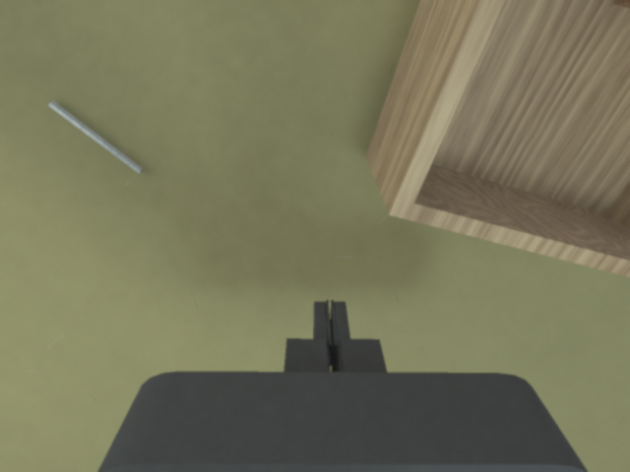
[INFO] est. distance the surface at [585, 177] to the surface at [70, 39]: 26.1 centimetres
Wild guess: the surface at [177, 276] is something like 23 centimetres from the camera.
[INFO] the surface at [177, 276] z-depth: 22.2 centimetres
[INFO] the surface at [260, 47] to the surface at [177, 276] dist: 14.2 centimetres
